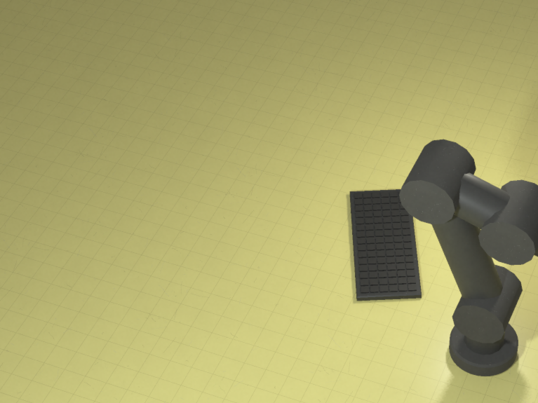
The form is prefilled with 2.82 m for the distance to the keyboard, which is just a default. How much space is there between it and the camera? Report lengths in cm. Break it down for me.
True size ≈ 12.9 cm
Endpoints: (353, 247), (415, 242)
Apparent size = √((415 - 353)² + (247 - 242)²) = 62 px
Focal length ≈ 1260 px
Distance from the camera = focal length · true size / apparent size = 1260 · 12.9 / 62 = 262.2 cm
